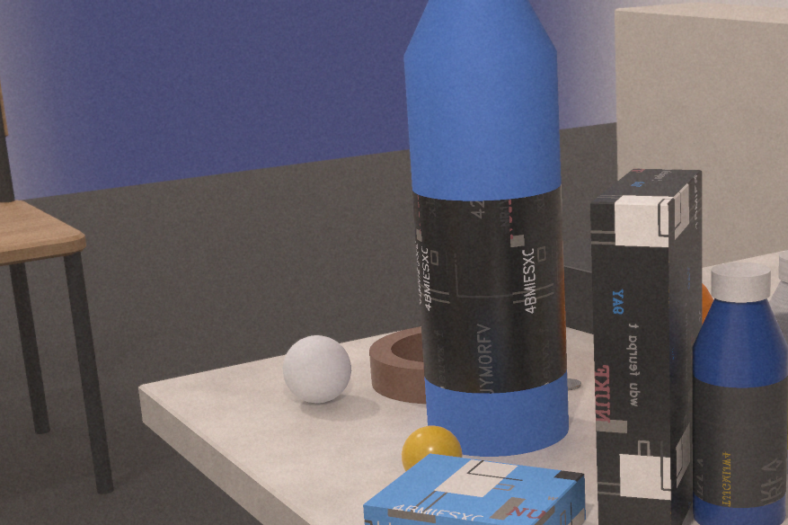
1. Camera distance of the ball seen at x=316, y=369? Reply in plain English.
The ball seen at x=316, y=369 sits about 91.2 centimeters away.
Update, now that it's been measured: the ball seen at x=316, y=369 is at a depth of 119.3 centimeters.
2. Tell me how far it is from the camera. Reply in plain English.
119.3 centimeters from the camera.
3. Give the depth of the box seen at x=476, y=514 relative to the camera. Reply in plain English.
That's 90.6 centimeters.
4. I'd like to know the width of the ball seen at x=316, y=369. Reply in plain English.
5.7 centimeters
